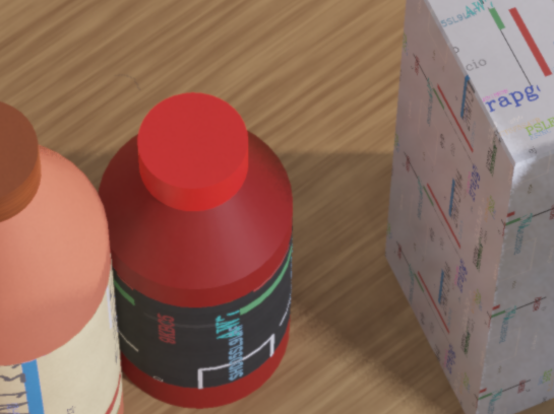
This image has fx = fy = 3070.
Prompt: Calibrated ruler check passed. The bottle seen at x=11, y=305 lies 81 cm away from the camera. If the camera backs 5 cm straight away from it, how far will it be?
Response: 86 cm

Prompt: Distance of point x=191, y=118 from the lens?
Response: ~84.1 cm

